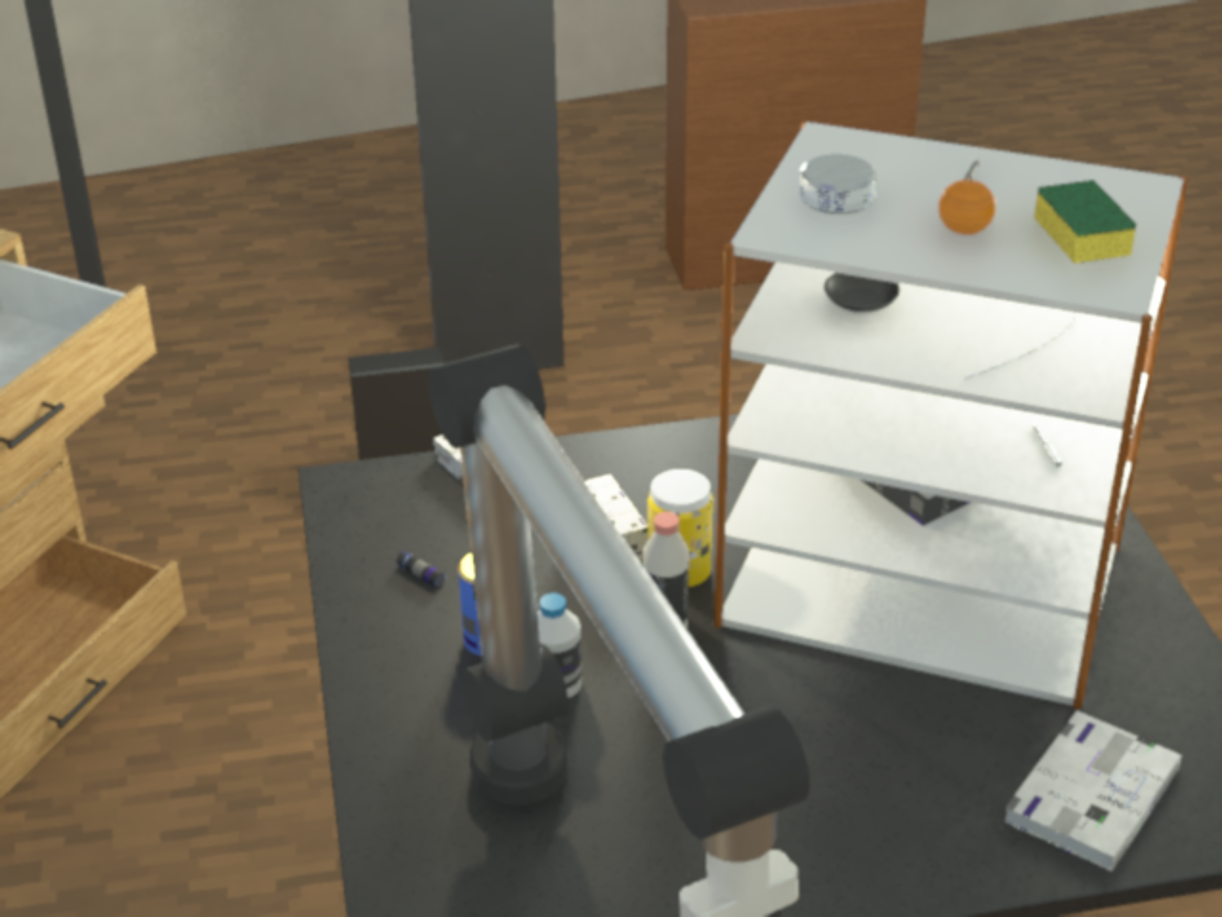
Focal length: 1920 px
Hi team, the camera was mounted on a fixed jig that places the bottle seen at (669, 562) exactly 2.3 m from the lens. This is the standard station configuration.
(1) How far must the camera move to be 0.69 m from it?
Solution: 1.61 m
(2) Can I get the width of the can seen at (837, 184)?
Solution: 0.08 m
